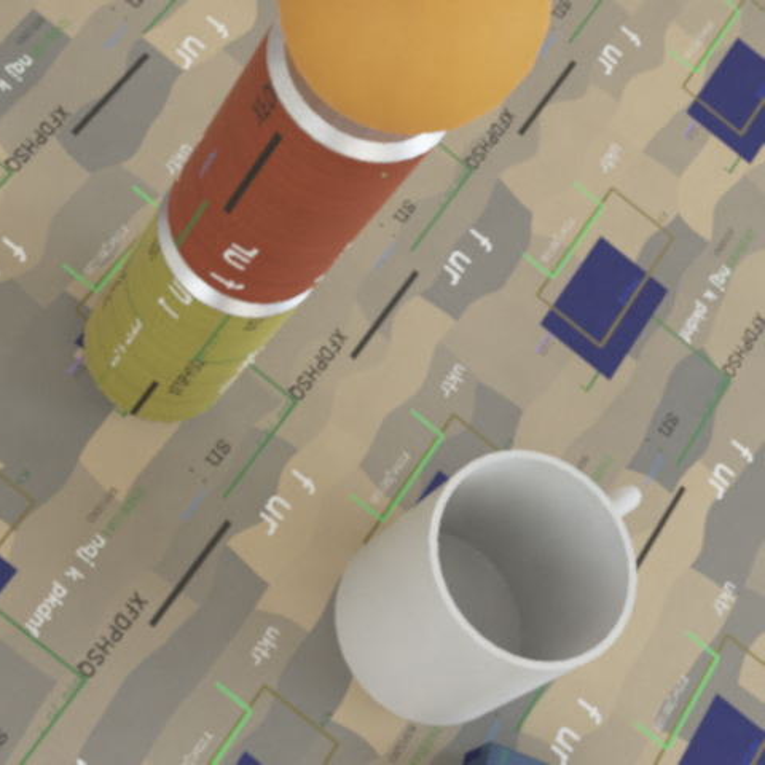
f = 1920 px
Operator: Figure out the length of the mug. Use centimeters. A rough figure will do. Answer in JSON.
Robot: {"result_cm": 13}
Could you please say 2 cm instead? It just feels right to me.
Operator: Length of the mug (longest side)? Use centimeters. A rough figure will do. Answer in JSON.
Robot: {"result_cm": 13}
